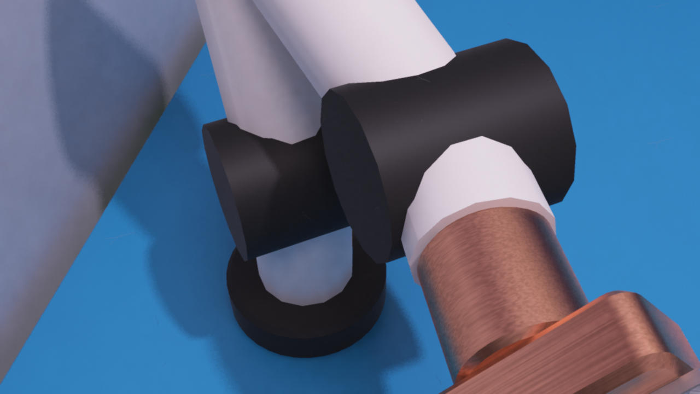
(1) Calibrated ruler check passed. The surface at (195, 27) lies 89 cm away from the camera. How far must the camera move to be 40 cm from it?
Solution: 49 cm
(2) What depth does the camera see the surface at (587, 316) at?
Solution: 29.9 cm
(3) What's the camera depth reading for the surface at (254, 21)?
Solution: 47.3 cm
